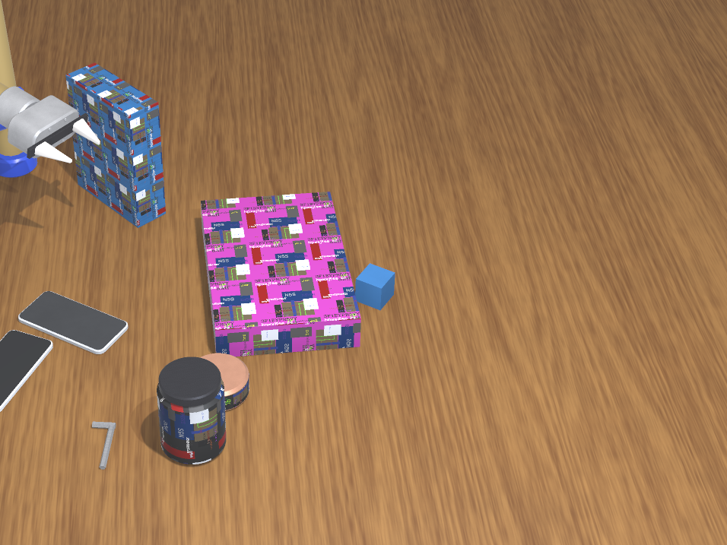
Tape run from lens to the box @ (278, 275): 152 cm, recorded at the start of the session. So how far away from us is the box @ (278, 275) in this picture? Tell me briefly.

The range from the camera to the box @ (278, 275) is 152 cm.

